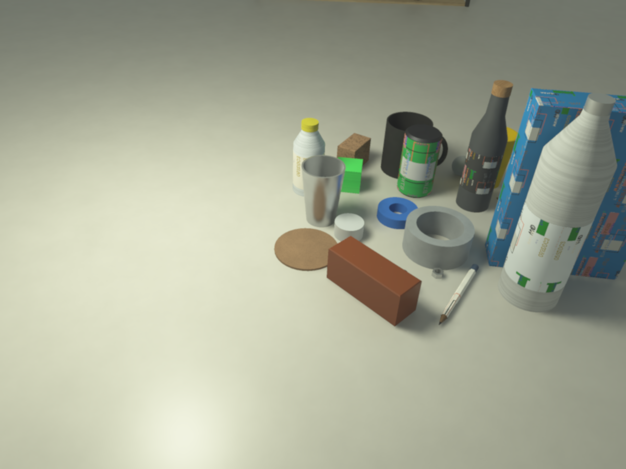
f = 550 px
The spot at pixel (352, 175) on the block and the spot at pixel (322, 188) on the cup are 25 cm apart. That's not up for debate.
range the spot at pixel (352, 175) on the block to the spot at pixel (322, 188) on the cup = 25 cm
